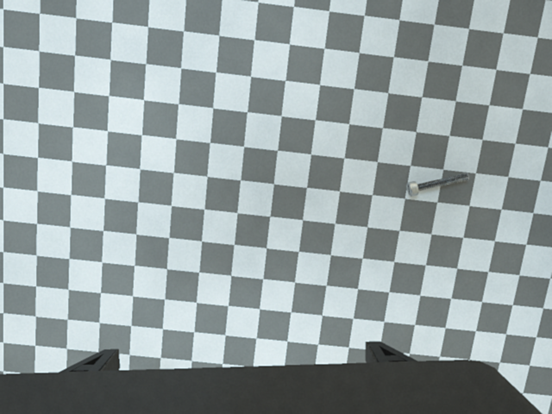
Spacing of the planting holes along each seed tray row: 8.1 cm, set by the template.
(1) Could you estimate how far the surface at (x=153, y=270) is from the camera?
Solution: About 15.6 cm.
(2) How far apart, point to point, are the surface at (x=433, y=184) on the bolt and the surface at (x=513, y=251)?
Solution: About 4.6 cm.
